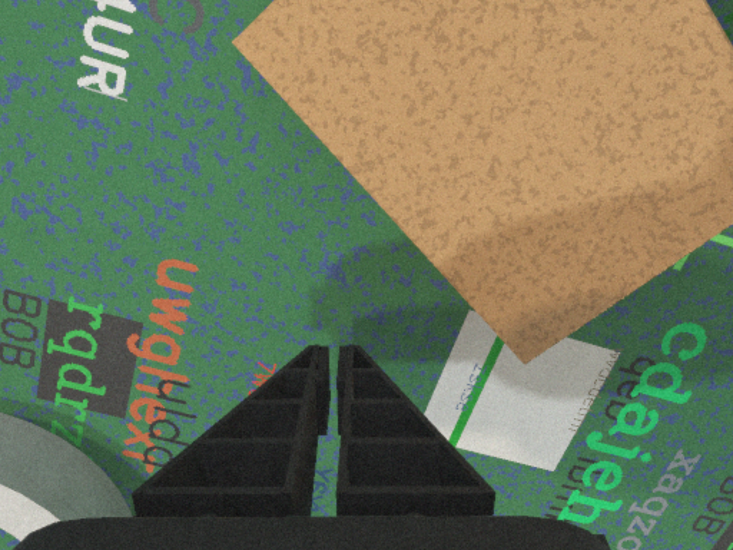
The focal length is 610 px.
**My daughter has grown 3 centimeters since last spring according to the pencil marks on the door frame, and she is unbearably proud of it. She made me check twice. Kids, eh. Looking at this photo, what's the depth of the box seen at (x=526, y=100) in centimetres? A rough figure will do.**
Around 12 centimeters.

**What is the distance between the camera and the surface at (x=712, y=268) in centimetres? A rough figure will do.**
Around 17 centimeters.

